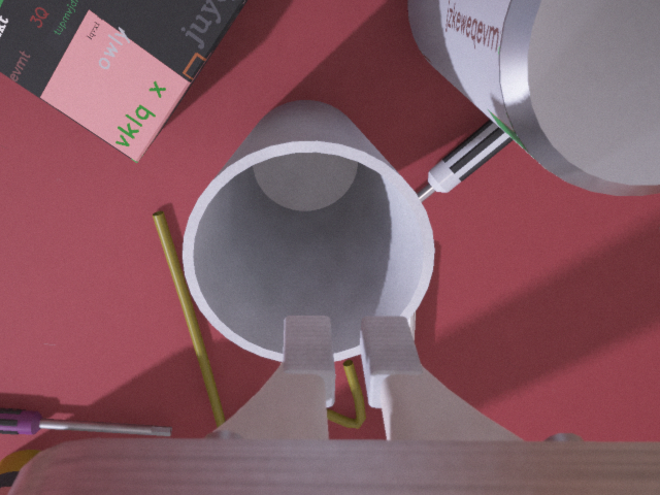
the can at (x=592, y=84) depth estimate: 12.1 centimetres
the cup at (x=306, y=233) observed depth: 24.3 centimetres
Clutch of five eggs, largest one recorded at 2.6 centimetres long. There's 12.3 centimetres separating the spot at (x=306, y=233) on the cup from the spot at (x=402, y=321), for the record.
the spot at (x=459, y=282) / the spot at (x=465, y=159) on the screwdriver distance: 6.1 centimetres
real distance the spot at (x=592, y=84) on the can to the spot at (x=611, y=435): 24.7 centimetres
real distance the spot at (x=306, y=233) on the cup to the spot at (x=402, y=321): 12.3 centimetres
